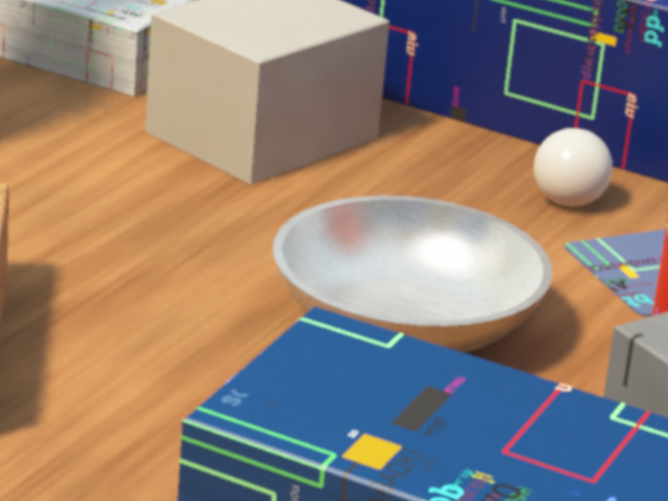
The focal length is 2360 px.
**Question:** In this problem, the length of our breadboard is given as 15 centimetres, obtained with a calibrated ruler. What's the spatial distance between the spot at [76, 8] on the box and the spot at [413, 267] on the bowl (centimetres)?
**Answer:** In the real scene, the spot at [76, 8] on the box and the spot at [413, 267] on the bowl are separated by 20.5 centimetres, point to point.

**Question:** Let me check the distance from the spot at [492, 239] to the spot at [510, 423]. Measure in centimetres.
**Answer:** The direct distance between the spot at [492, 239] and the spot at [510, 423] works out to 21.2 centimetres.

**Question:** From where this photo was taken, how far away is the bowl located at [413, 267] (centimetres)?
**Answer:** The range from the camera to the bowl located at [413, 267] is 79.6 centimetres.

